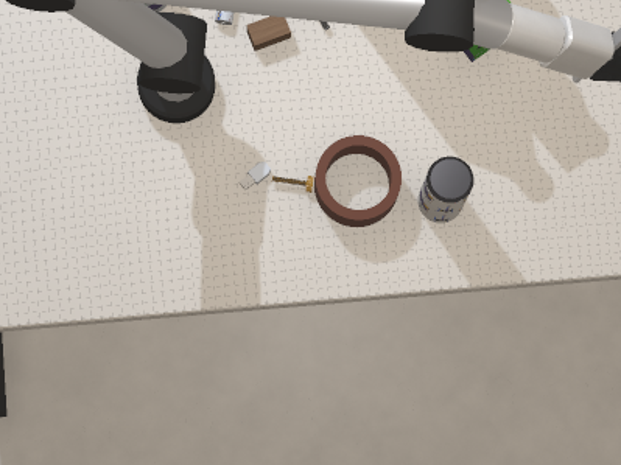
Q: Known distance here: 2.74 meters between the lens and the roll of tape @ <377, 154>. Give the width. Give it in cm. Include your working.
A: Distance = 274.0 cm, as given
Edge pixels: (315, 181), (400, 181)
Span in the image = 400 - 315 = 85 px
Focal length: about 2270 px
Real span = distance * span in the image / focal length = 274.0 * 85 / 2270 = 10.3 cm
